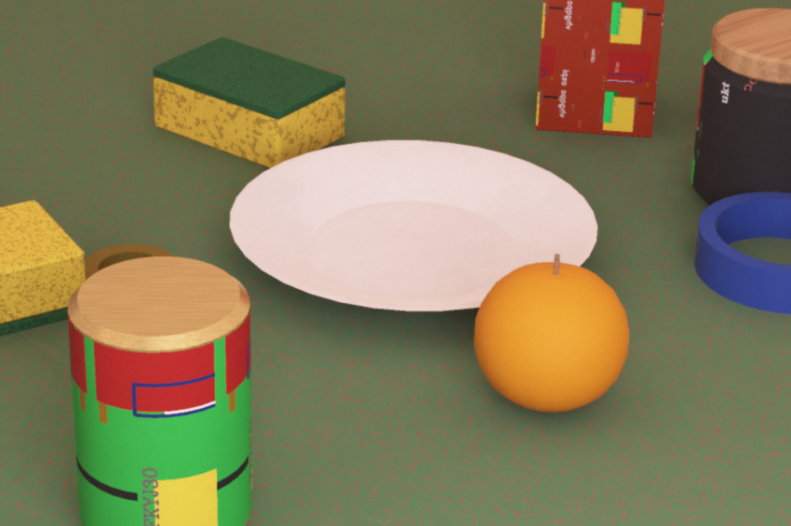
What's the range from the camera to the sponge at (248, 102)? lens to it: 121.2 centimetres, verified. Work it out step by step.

Depth = 121.2 cm (your figure)
There's nothing to calculate: the depth is 121.2 cm.
